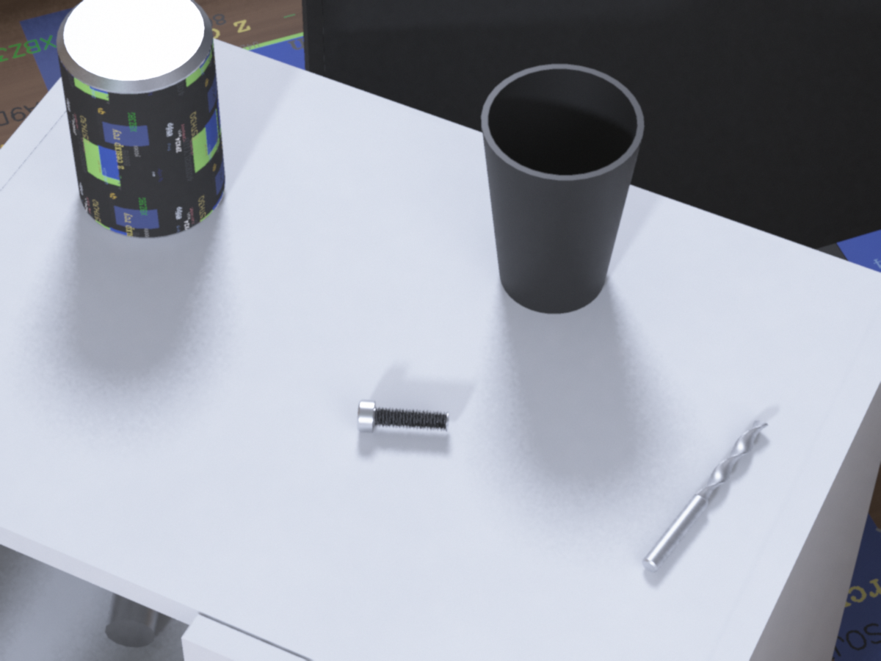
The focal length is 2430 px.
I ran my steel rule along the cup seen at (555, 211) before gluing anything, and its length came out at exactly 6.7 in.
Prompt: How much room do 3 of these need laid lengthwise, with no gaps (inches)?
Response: 20.1 in

